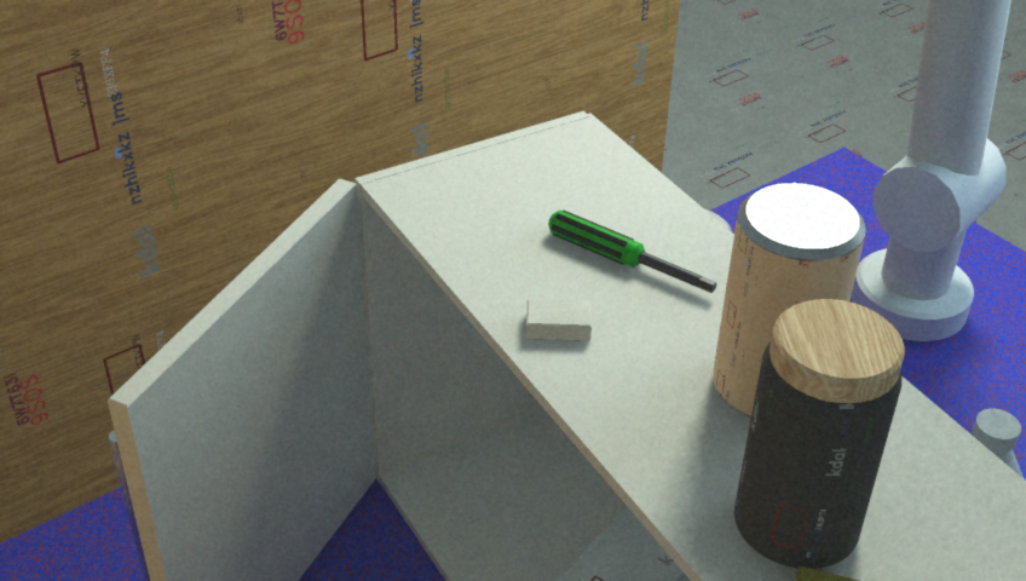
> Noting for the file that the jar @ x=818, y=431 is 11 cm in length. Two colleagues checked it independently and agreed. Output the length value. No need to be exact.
11 cm
